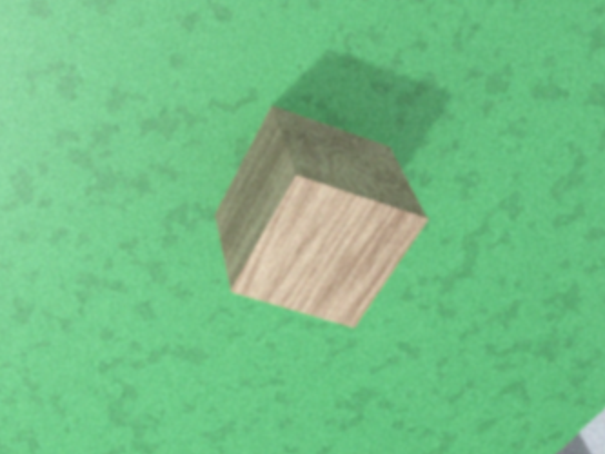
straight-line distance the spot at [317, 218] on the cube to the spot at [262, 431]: 15.2cm
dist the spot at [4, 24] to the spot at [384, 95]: 13.1cm
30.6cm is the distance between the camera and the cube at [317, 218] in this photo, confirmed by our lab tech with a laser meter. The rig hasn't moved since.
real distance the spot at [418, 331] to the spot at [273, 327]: 6.1cm
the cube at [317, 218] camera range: 30.6cm
